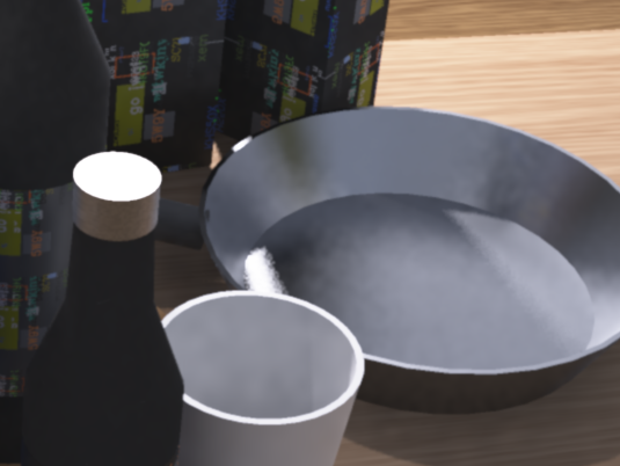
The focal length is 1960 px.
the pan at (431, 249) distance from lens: 42 inches
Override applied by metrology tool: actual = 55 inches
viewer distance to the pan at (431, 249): 55 inches
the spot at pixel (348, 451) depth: 48 inches
